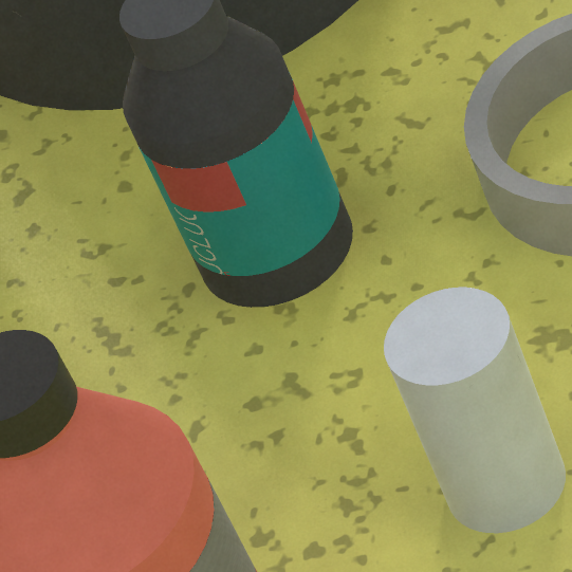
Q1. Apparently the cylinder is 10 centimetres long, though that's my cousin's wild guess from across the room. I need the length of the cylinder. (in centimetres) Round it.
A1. Approx. 7 centimetres.

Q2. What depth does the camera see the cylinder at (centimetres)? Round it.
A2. Approx. 78 centimetres.

